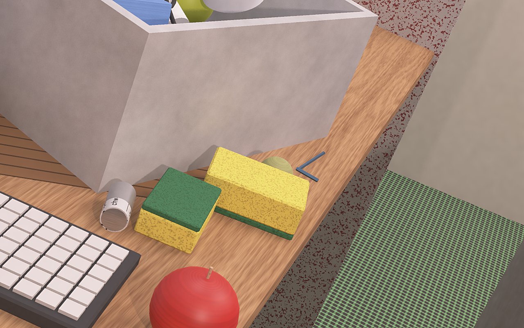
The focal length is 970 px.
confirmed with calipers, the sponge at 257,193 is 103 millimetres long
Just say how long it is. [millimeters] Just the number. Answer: 103
